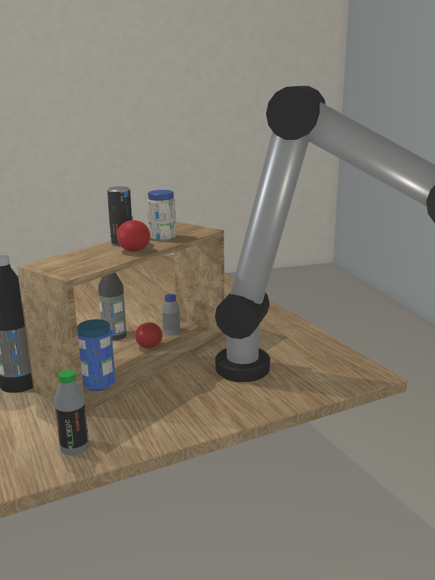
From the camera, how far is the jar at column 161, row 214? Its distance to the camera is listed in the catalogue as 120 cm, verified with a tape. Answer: 120 cm
